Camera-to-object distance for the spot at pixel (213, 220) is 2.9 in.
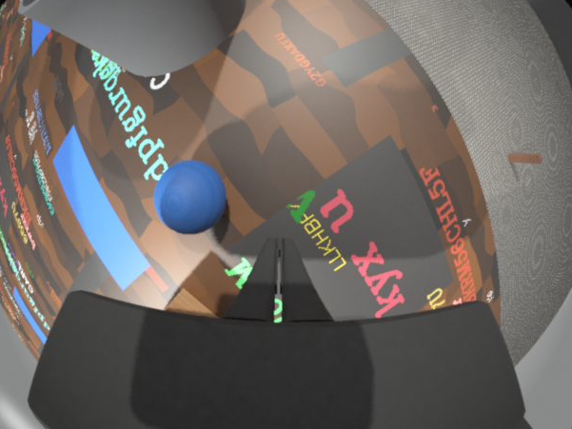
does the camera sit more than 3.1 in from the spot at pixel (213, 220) No
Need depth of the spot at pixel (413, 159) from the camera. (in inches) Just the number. 3.5
